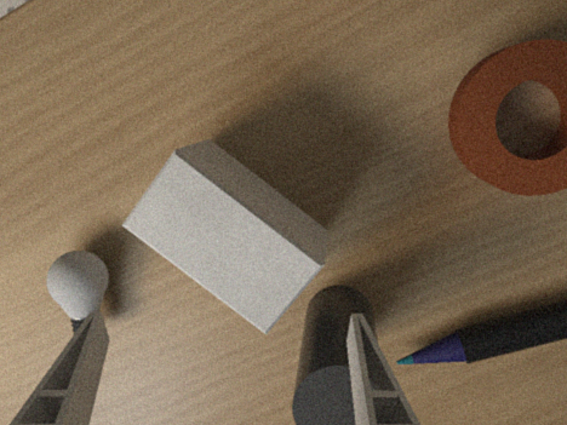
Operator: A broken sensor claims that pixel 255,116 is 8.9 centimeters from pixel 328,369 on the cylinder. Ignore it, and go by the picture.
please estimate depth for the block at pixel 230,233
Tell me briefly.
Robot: 19.8 centimeters or so.
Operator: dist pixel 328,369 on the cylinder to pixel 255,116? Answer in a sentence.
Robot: I get 11.9 centimeters.
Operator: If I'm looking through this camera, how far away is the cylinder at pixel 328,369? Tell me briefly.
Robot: Somewhere near 17.9 centimeters.
